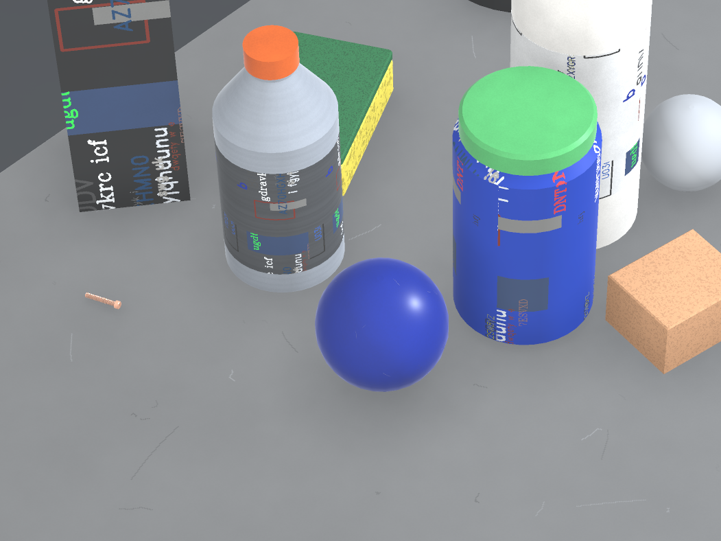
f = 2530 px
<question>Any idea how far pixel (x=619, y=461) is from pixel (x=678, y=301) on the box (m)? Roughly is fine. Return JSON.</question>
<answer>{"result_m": 0.1}</answer>
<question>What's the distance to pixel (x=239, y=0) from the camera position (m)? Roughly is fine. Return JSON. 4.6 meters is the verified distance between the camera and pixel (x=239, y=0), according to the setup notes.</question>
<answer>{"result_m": 4.6}</answer>
